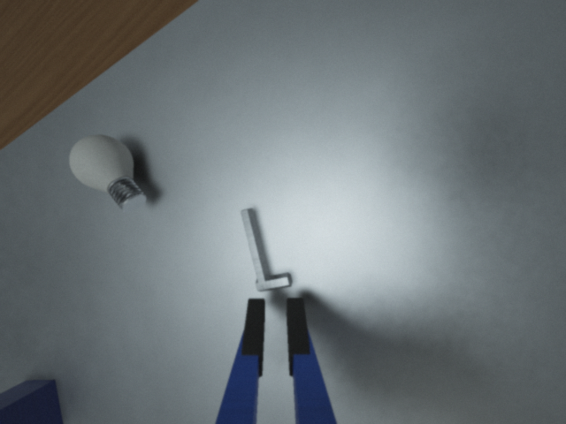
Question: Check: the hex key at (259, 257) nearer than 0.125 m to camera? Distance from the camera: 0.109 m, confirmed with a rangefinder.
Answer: Yes

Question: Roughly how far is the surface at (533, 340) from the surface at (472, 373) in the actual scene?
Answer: Approx. 0.02 m

